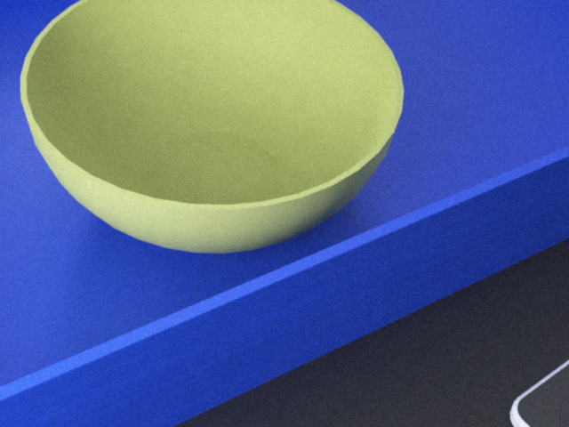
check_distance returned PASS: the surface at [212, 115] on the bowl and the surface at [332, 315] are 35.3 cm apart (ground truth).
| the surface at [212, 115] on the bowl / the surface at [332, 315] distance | 35.3 cm. |
